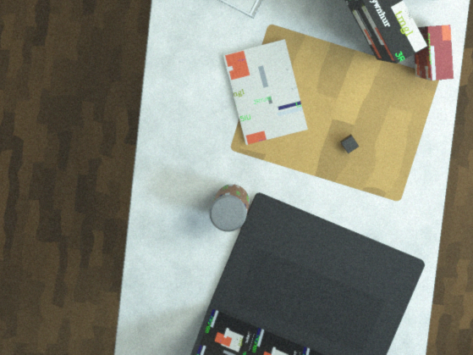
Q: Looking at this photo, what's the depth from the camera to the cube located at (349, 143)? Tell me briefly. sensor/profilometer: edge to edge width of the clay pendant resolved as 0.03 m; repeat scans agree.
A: Its depth is about 1.58 m.
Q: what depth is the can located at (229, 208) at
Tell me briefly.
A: The can located at (229, 208) sits about 1.49 m away.
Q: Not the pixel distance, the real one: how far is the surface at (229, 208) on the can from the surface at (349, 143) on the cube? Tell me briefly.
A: I get 0.26 m.
